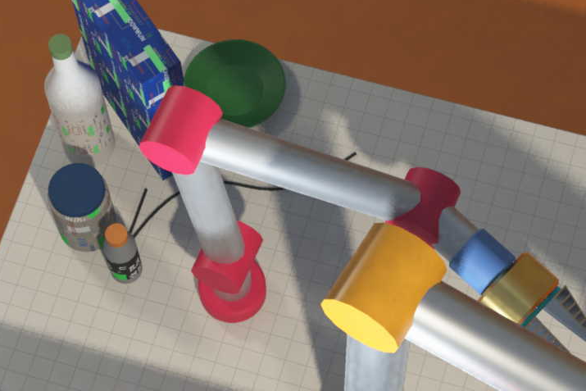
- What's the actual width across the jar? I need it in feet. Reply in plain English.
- Looks like 0.3 ft.
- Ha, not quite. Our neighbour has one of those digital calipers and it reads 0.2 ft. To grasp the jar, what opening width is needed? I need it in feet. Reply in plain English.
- 0.2 ft, as you mentioned.
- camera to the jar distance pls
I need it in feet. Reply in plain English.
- The camera is 6.1 ft from the jar.
